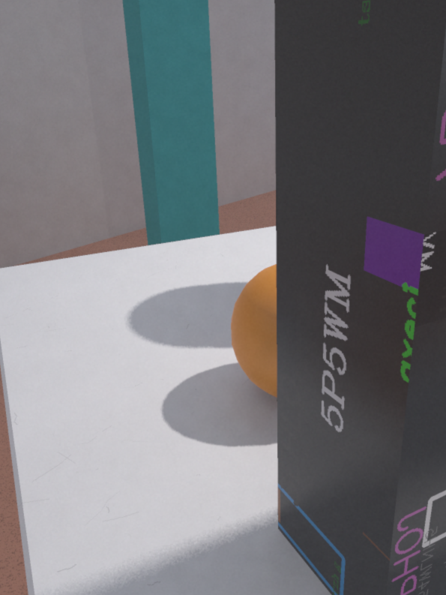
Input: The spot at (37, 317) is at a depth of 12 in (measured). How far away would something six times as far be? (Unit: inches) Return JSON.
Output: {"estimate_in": 72}
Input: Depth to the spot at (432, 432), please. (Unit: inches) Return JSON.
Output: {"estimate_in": 4}
